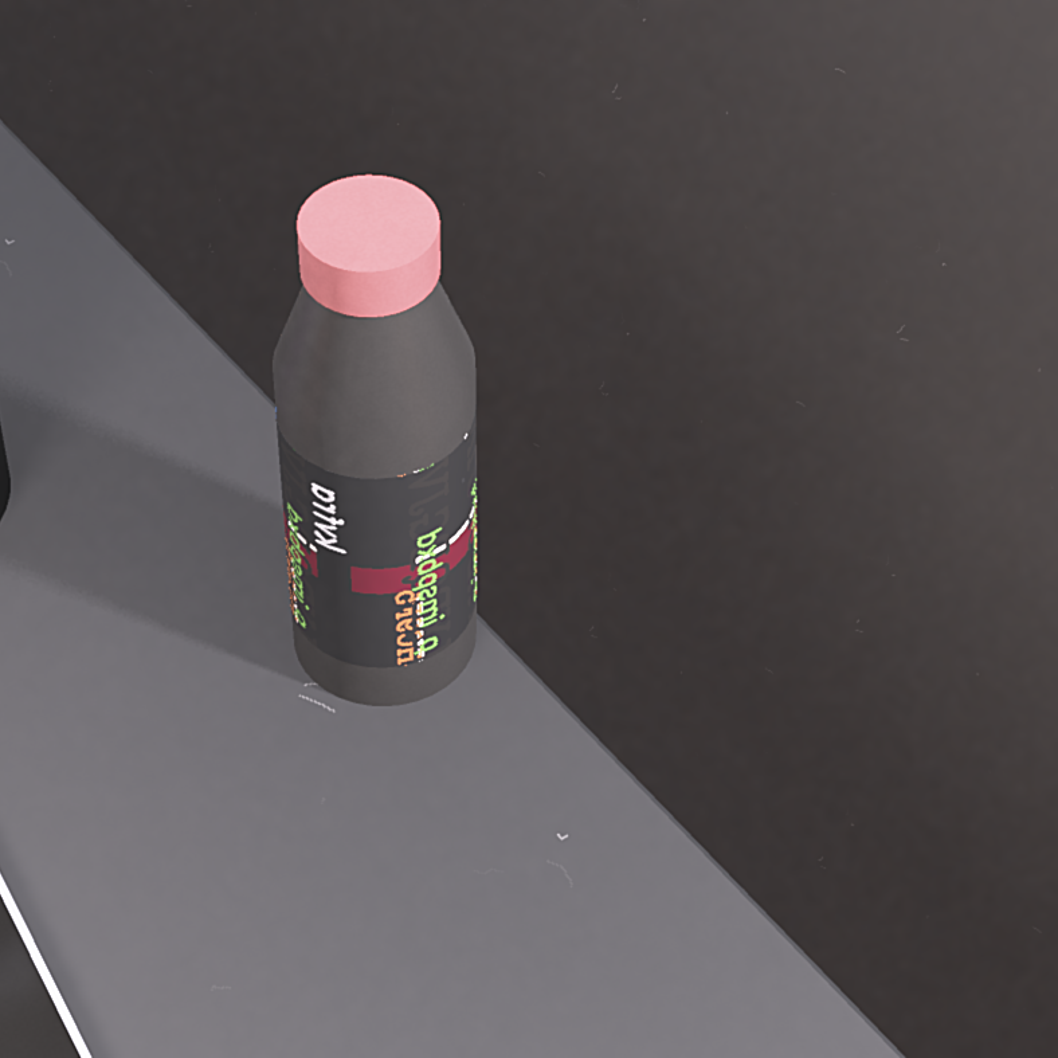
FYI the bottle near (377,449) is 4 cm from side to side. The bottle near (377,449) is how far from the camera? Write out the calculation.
Physical size = 4.0 cm, as given
Edge pixels: (279, 443), (476, 438)
Size in the image = √((476 − 279)² + (443 − 438)²) = 197 px
Focal length ≈ 2890 px
Depth = focal length × physical size ÷ size in the image = 2890 × 4.0 ÷ 197 = 58.7 cm
